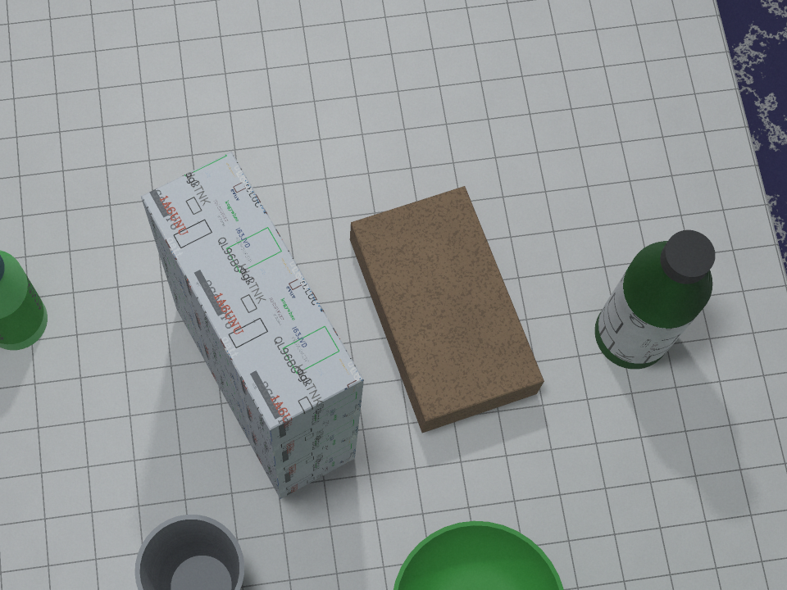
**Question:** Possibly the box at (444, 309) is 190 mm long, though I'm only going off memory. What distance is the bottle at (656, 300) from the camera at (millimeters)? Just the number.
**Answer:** 863

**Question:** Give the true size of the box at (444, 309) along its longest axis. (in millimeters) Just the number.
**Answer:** 154

